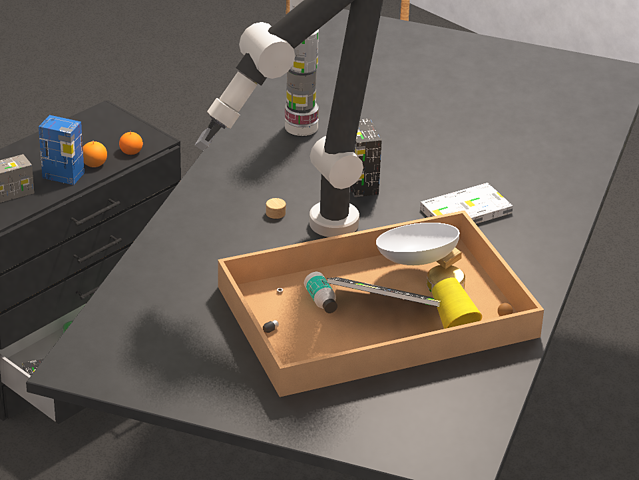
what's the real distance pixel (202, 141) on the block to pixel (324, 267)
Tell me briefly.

Somewhere around 0.42 m.

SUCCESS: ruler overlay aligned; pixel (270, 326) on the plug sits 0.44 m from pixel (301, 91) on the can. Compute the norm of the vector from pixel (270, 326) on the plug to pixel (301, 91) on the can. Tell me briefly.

Straight line: 0.44 m.

